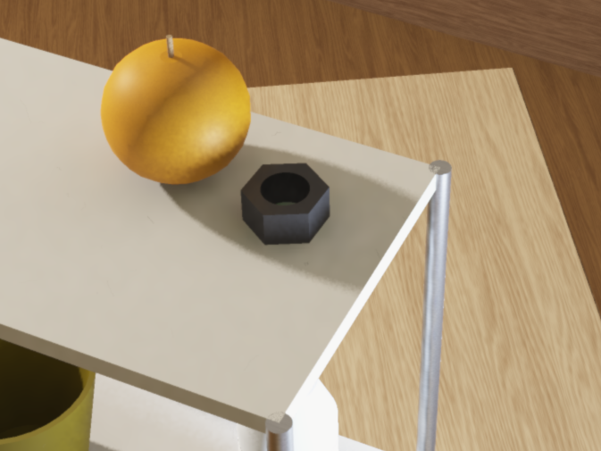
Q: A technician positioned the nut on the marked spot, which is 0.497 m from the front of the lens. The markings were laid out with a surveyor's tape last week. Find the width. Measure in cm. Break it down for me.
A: Distance = 49.7 cm (your figure)
Endpoints: (241, 205), (329, 202)
Span in pixels = sqrt((329 - 241)^2 + (205 - 202)^2) = 88 px
Focal length: about 1480 px
Real span = distance * span in pixels / focal length = 49.7 * 88 / 1480 = 3.0 cm
